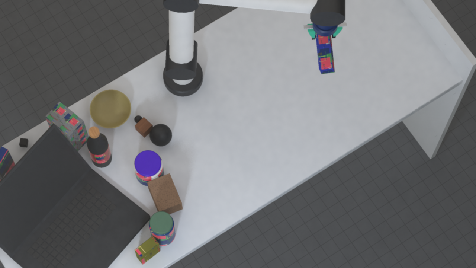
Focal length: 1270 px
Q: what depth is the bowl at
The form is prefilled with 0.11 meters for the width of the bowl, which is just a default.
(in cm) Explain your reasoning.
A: True size ≈ 12.3 cm
Endpoints: (89, 109), (131, 109)
Apparent size = 131 − 89 = 42 px
Distance from the camera = focal length × true size ÷ apparent size = 1270 × 12.3 ÷ 42 = 371.9 cm
